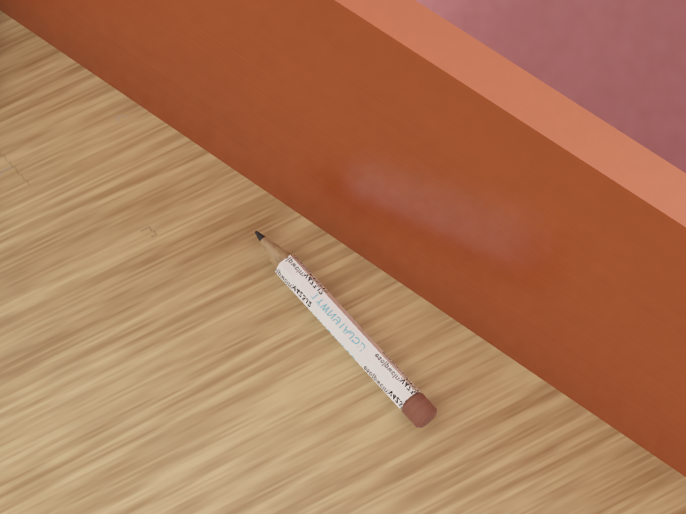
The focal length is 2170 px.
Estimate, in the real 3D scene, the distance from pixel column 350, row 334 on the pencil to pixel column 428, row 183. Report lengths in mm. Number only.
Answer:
89
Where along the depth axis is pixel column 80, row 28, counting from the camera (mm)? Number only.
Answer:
781
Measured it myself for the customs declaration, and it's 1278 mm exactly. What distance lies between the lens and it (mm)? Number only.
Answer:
1278
